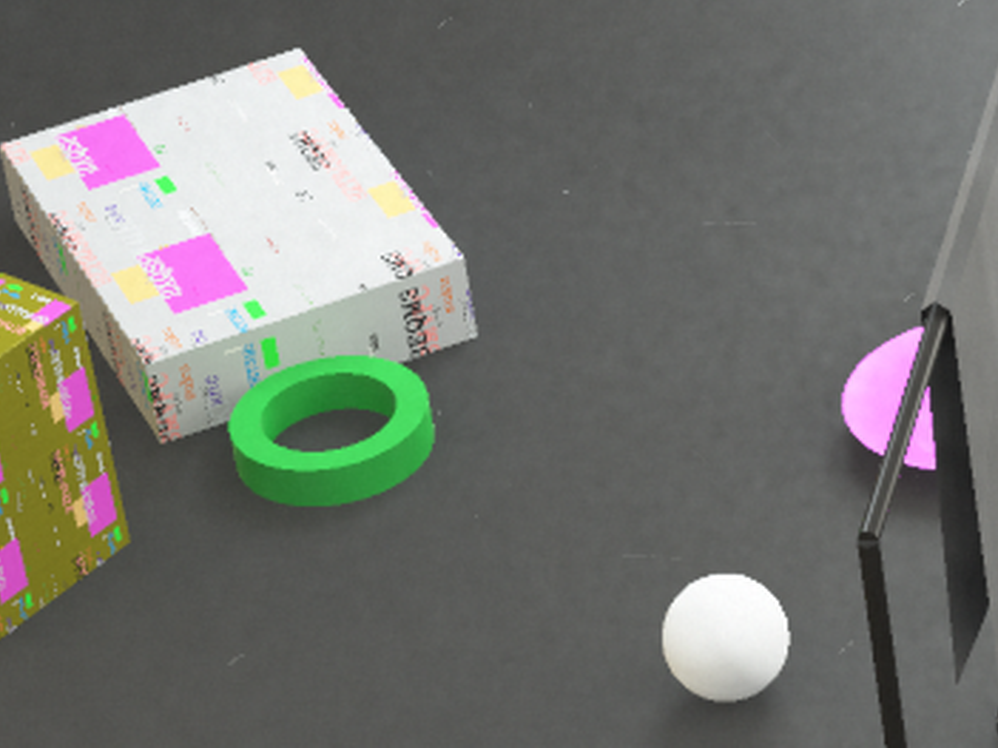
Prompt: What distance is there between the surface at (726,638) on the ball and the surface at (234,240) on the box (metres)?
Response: 0.5 m

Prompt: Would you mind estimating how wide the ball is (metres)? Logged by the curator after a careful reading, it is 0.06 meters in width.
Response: 0.06 m

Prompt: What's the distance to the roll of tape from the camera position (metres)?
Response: 2.95 m

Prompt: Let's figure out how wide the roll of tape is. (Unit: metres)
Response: 0.1 m

